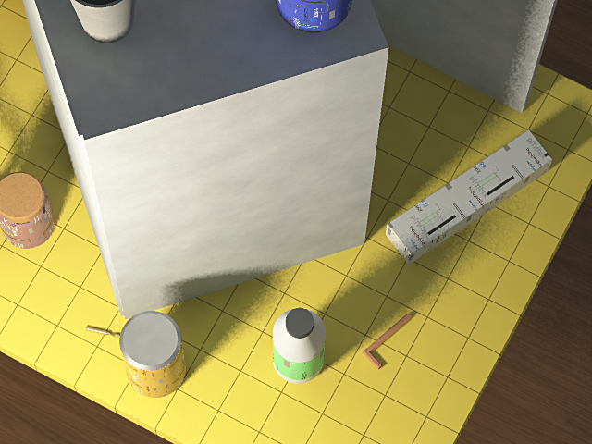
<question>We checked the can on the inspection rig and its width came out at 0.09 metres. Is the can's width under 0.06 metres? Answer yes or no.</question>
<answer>No</answer>
